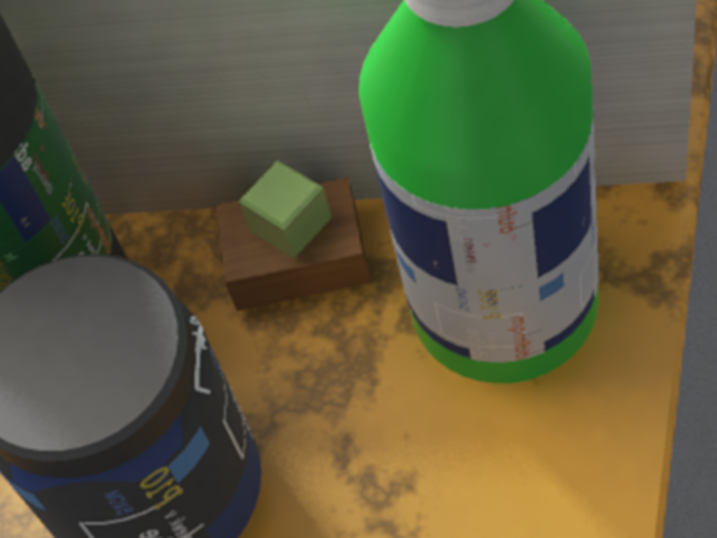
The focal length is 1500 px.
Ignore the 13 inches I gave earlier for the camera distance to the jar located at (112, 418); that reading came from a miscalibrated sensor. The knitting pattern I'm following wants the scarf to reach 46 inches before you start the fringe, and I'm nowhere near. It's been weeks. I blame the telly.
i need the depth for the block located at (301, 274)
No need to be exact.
It's roughly 20 inches from the lens.
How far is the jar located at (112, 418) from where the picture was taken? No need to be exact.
Maybe 15 inches.
